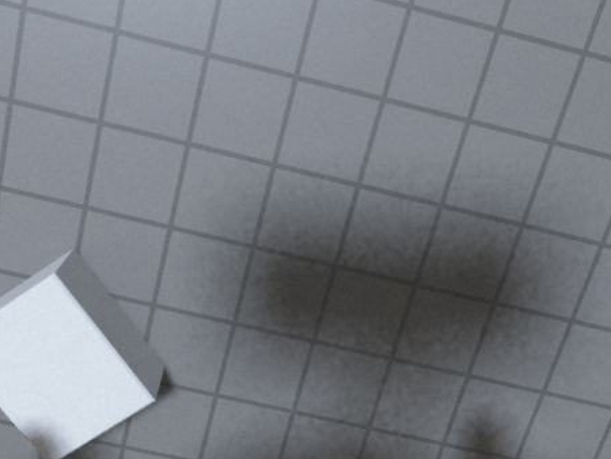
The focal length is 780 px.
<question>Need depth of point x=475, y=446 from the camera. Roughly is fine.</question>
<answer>0.19 m</answer>
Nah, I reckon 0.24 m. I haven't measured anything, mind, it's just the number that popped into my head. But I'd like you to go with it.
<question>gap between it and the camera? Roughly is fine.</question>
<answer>0.19 m</answer>
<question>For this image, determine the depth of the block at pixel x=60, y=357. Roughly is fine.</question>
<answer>0.16 m</answer>
